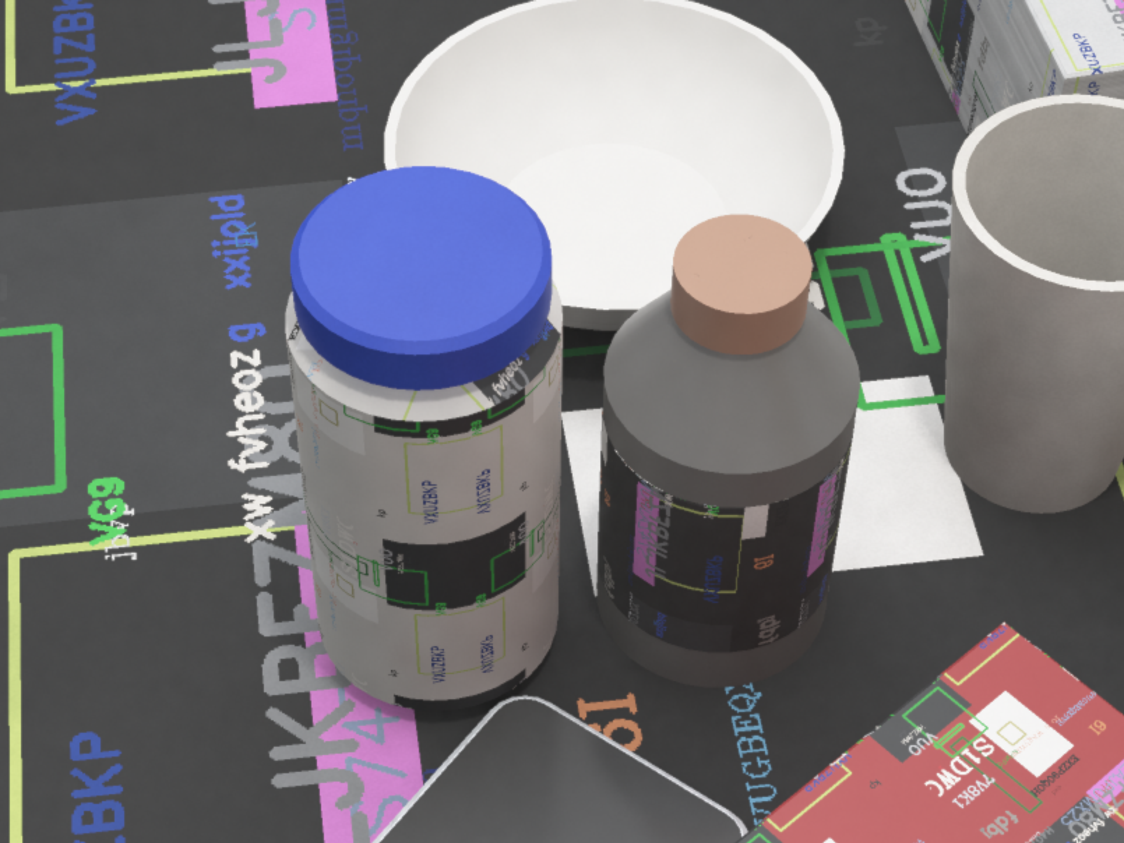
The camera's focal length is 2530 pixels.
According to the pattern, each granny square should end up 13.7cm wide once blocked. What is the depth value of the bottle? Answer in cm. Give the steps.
Real span: about 5.6 cm
Edges: (602, 433), (846, 467)
Span in pixels = sqrt((846 - 602)^2 + (467 - 433)^2) = 246 px
Depth = focal length * real span / span in pixels = 2530 * 5.6 / 246 = 57.6 cm
